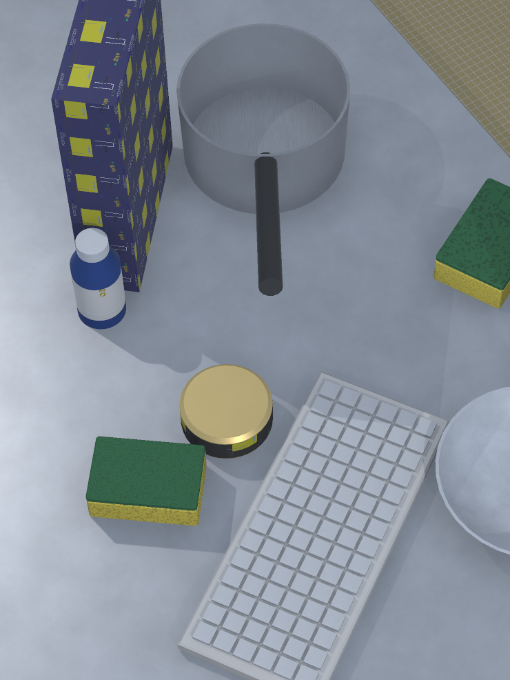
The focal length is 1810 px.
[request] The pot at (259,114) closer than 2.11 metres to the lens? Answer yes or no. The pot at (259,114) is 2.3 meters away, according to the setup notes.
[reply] no
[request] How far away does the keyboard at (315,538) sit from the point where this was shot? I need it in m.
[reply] 1.96
